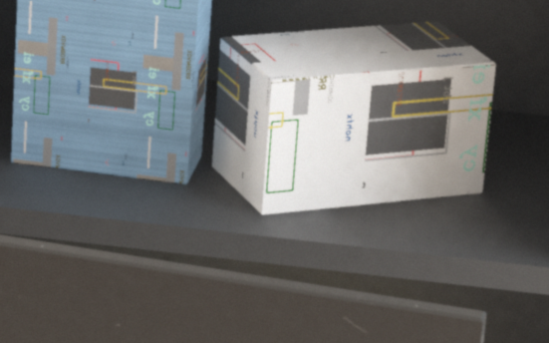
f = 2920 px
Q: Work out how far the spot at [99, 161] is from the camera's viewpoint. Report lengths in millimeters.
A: About 1490 mm
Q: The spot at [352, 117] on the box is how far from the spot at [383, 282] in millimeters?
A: About 231 mm
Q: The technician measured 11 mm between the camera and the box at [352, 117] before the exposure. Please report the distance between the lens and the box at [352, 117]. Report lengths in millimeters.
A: That 11 mm doesn't fit this picture. I'd estimate 1457 mm.
